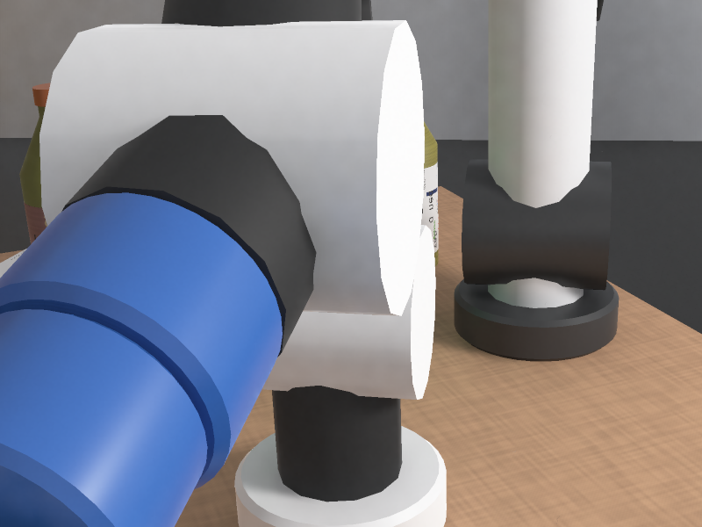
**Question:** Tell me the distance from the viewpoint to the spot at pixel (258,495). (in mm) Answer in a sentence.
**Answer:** It's 556 millimetres away.

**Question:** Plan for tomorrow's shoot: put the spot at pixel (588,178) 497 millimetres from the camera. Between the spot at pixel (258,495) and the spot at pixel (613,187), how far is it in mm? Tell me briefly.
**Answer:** roughly 3139 millimetres

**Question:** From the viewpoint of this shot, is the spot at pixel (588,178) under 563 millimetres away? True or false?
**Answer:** False

